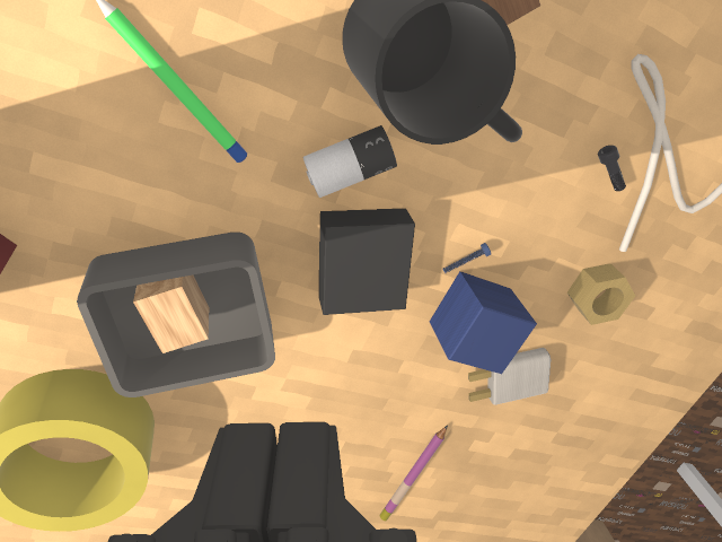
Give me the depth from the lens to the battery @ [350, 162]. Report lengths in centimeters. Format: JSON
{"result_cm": 34.4}
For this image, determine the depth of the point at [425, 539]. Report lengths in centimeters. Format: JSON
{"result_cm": 59.1}
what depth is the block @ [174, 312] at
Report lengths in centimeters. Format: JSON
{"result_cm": 35.8}
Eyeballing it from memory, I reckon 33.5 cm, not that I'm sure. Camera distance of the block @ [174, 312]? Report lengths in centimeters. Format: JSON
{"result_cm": 35.8}
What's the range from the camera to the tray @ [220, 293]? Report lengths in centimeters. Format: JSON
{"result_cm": 39.7}
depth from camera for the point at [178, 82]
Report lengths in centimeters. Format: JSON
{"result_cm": 32}
